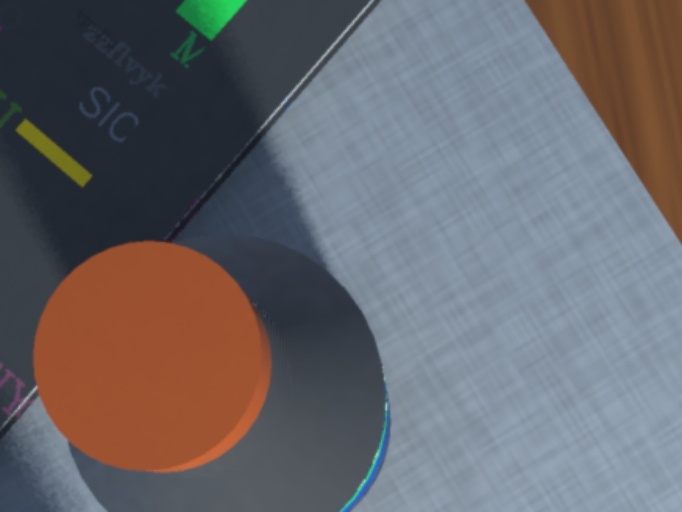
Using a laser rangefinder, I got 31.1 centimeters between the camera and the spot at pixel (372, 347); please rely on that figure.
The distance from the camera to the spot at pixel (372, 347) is 31.1 centimeters.
